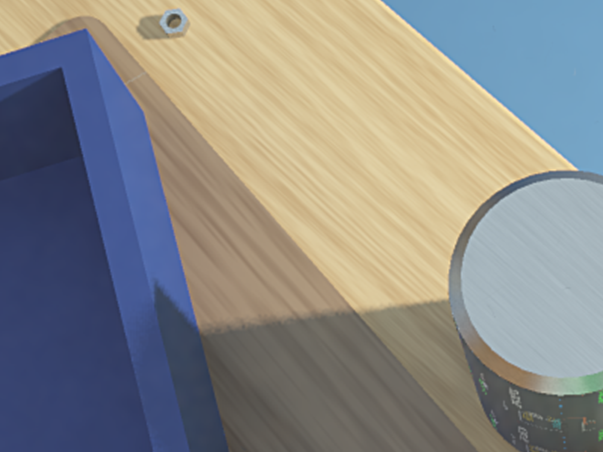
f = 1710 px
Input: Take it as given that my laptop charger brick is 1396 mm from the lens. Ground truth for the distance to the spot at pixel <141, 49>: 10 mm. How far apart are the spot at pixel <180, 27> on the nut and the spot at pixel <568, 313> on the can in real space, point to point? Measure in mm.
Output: 236 mm.
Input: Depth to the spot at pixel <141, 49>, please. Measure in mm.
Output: About 655 mm, going by the photo. Is 10 mm a typo?
